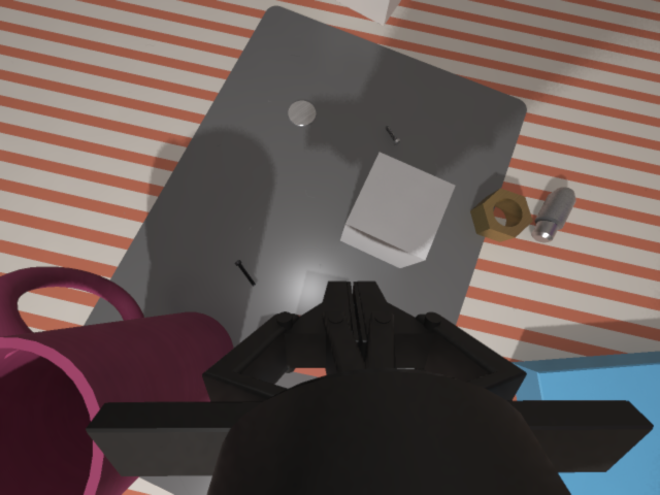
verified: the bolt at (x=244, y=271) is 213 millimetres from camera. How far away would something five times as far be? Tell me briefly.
That would be 1065 millimetres.
